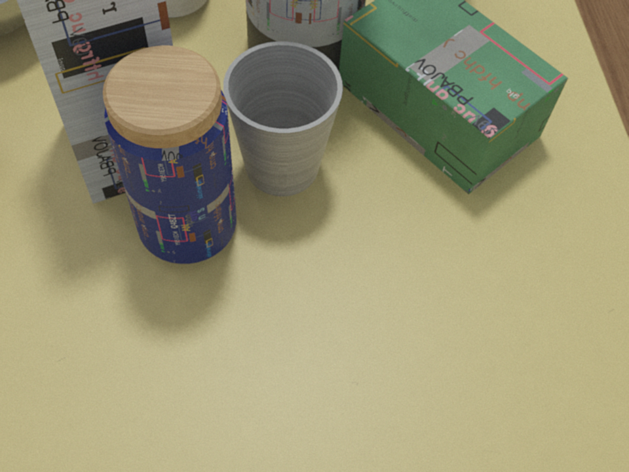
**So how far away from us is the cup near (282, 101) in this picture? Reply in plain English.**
Along the camera's viewing axis, the cup near (282, 101) is 530 mm out.

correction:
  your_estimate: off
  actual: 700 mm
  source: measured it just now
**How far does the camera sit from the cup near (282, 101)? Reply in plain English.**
The z-distance from the camera to the cup near (282, 101) is 700 mm.

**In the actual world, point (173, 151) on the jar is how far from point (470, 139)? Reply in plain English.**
The distance from point (173, 151) on the jar to point (470, 139) is 268 mm.

